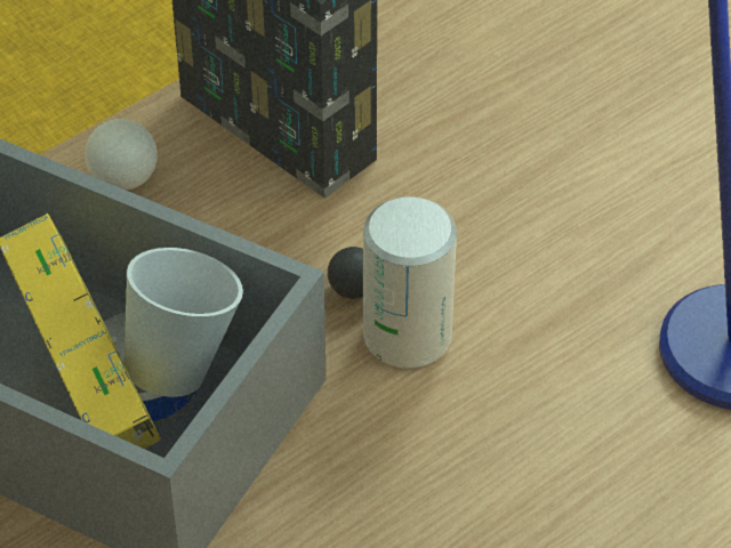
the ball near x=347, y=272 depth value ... 1.6 m
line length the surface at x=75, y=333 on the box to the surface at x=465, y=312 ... 0.3 m
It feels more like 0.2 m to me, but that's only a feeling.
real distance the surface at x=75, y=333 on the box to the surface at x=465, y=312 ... 0.3 m
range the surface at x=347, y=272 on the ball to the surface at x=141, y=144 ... 0.2 m
